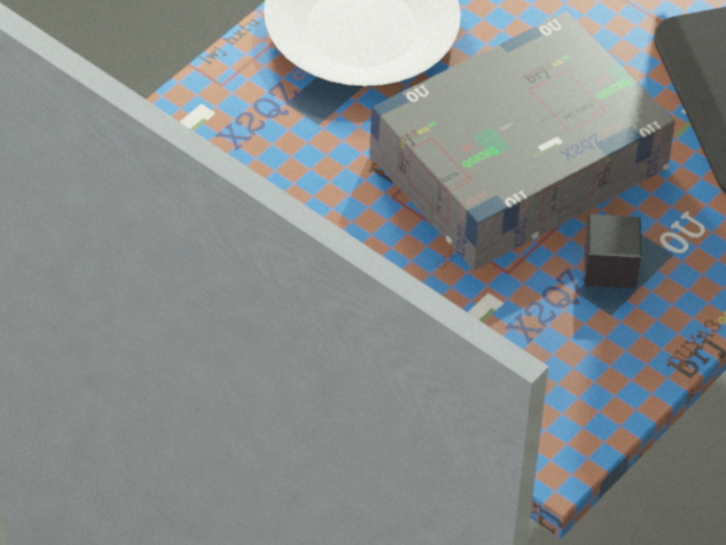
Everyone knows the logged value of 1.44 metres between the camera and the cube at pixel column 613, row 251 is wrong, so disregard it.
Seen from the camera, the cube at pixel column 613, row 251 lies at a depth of 2.8 metres.
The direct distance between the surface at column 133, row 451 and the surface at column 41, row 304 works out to 0.16 metres.
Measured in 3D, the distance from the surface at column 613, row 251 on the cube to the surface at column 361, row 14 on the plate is 0.37 metres.
